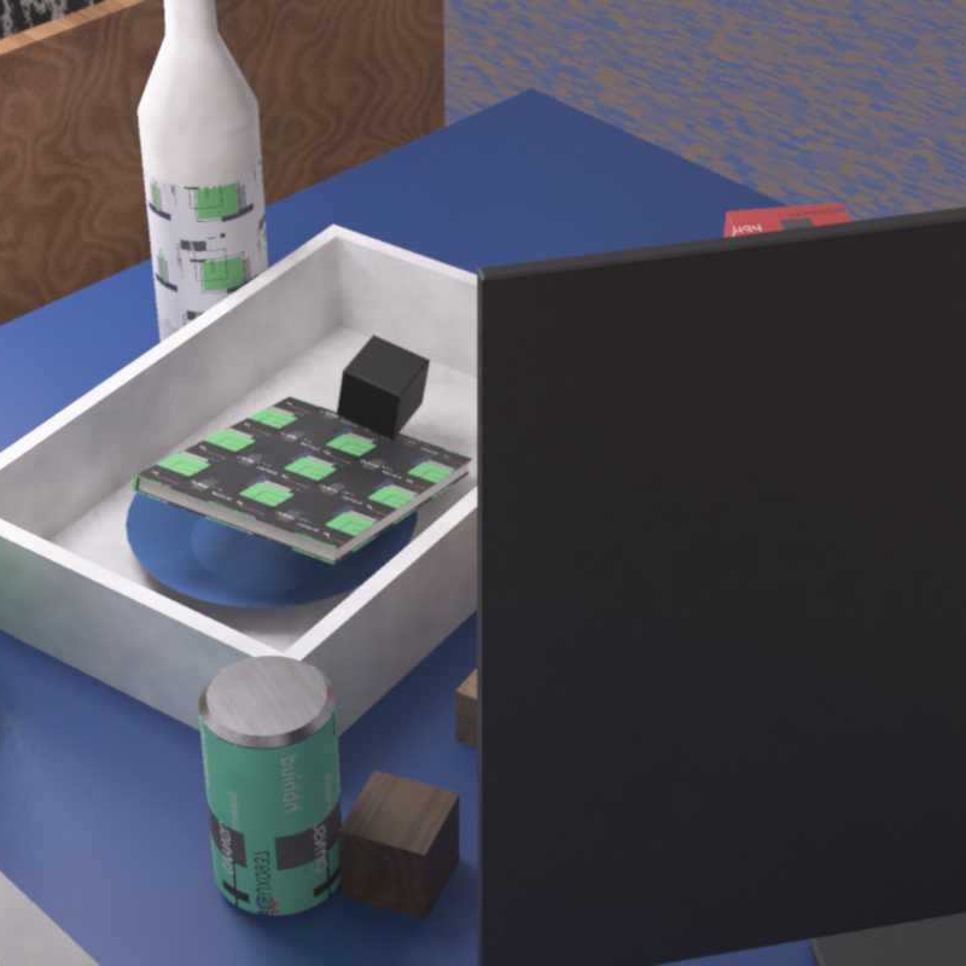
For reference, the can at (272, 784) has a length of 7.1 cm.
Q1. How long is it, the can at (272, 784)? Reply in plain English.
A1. The stated value is 7.1 cm.

